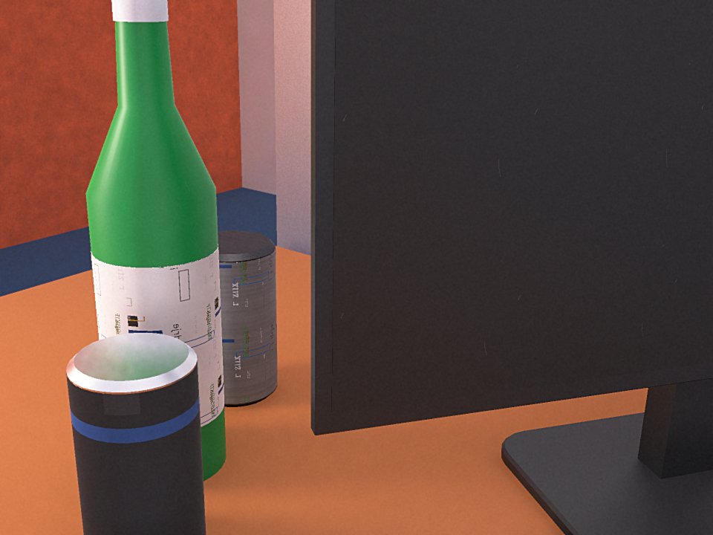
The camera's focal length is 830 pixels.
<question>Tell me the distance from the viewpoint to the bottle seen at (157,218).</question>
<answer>46.9 centimeters</answer>
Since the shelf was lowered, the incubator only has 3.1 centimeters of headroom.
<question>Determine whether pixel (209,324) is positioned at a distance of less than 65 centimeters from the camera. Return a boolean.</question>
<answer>true</answer>
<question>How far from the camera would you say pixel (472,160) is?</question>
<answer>40.9 centimeters</answer>
